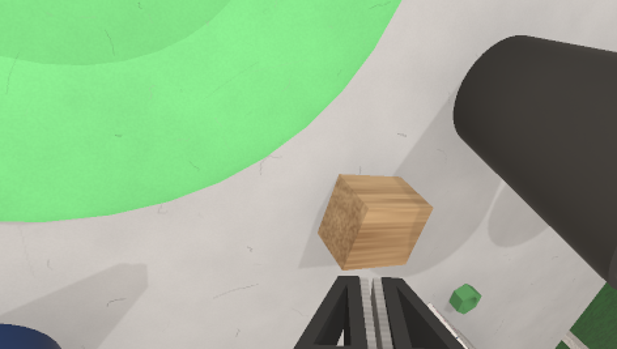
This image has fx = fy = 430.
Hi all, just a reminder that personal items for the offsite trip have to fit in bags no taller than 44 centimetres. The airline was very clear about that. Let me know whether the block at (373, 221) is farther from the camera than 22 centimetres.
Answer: No
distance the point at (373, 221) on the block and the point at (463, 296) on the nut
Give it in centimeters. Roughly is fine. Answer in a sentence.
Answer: Measured in 3D, the distance from the point at (373, 221) on the block to the point at (463, 296) on the nut is 16 centimetres.
